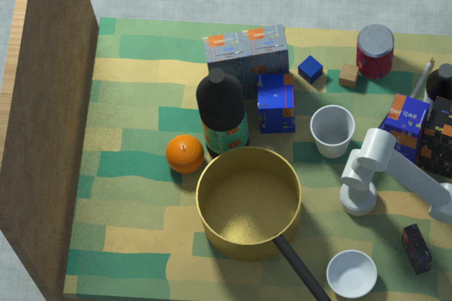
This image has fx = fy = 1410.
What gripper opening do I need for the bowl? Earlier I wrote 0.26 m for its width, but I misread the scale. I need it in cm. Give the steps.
Depth ≈ 271.6 cm
Edge pixels: (326, 273), (376, 273)
Apparent size = 376 − 326 = 50 px
Actual size = depth × apparent size / focal length = 271.6 × 50 / 1410 = 9.6 cm
